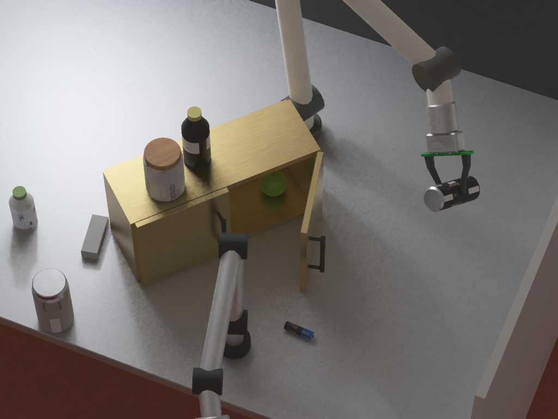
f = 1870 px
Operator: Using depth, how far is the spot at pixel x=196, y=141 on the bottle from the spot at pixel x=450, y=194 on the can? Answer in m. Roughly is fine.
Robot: Straight line: 0.5 m.
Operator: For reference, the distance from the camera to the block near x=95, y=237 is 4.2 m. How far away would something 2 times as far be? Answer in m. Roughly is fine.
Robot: It works out to 8.4 m.
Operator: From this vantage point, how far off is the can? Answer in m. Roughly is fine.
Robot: The camera is 3.9 m from the can.
